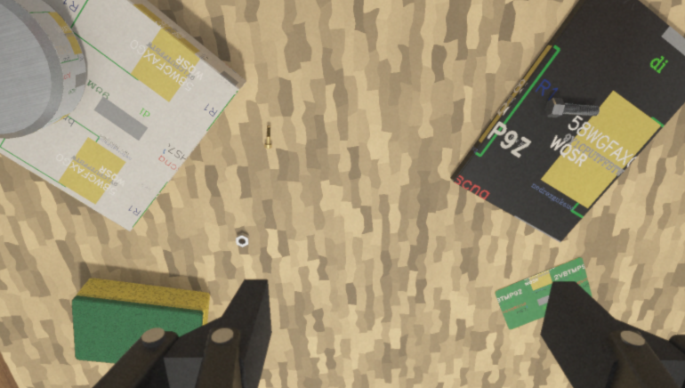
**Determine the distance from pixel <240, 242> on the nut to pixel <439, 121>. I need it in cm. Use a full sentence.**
Taking depth into account, pixel <240, 242> on the nut and pixel <439, 121> are 19.2 centimeters apart.

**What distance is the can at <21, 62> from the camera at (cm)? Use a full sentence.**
Along the camera's viewing axis, the can at <21, 62> is 23.4 centimeters out.

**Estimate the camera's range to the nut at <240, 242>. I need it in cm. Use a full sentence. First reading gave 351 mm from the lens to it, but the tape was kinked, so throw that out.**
In camera coordinates, the nut at <240, 242> has a depth of 36 centimeters.

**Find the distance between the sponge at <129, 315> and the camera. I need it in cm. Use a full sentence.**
The sponge at <129, 315> has a depth from the camera of 35.1 centimeters.

